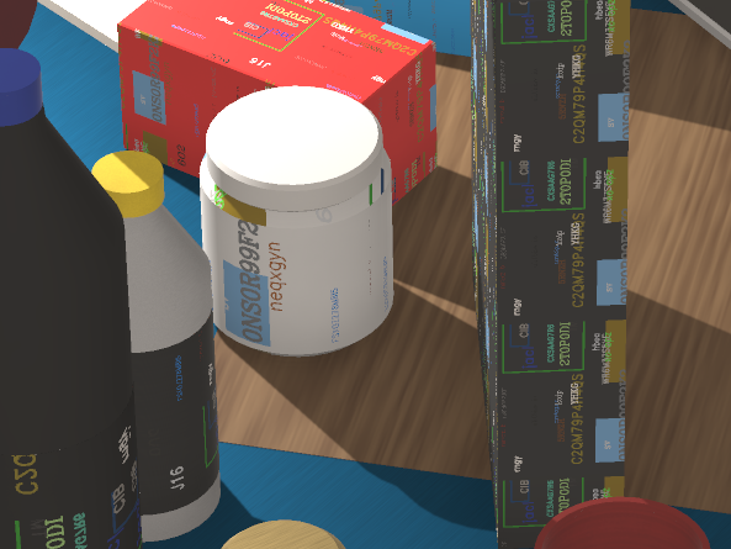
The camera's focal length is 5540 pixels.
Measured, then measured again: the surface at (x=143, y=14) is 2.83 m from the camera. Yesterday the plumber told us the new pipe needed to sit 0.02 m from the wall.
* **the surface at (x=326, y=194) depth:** 2.67 m
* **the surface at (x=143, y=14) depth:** 2.83 m
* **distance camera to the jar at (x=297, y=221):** 2.68 m
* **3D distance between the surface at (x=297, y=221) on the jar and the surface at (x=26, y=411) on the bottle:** 0.32 m
